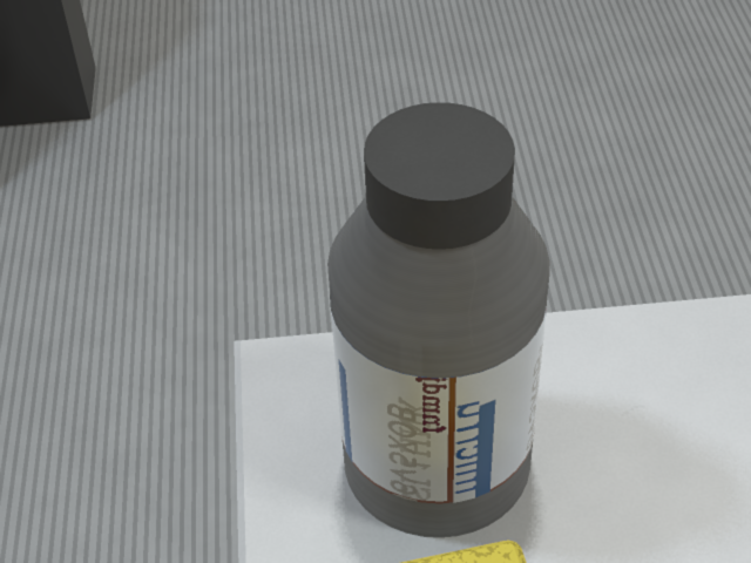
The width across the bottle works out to 0.05 metres.
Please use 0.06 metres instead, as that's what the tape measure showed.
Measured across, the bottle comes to 0.06 metres.
